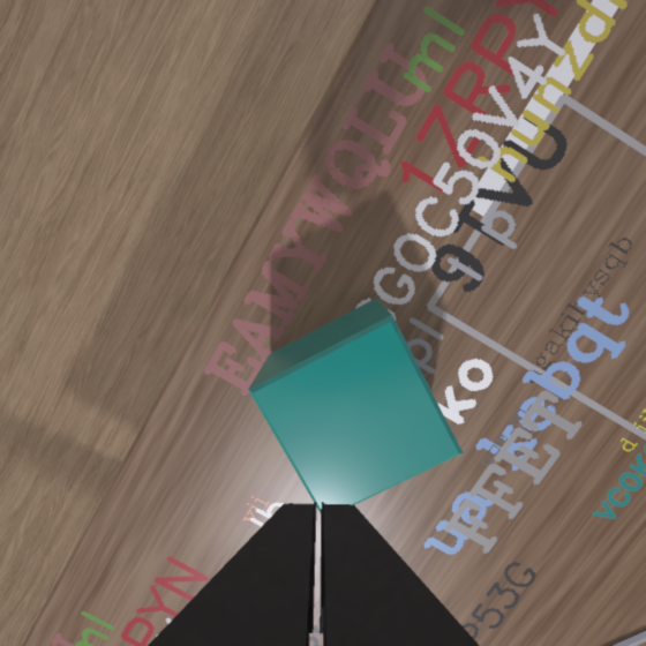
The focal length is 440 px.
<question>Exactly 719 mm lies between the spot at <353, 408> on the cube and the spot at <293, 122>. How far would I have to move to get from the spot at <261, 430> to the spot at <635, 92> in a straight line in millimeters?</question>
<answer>Approximately 169 mm.</answer>
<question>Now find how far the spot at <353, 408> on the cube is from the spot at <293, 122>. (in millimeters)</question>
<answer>719 mm.</answer>
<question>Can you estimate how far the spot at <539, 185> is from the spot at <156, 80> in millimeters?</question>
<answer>Approximately 768 mm.</answer>
